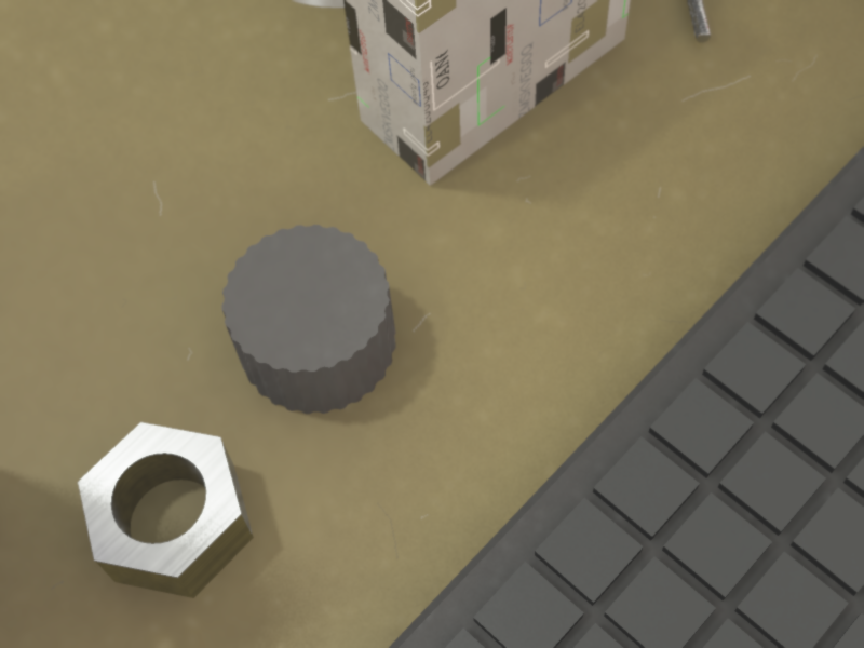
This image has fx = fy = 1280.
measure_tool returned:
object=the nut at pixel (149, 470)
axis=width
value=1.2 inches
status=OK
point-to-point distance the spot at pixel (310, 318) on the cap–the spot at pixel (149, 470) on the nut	1.7 inches
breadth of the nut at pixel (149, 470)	1.2 inches
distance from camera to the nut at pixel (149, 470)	9.7 inches
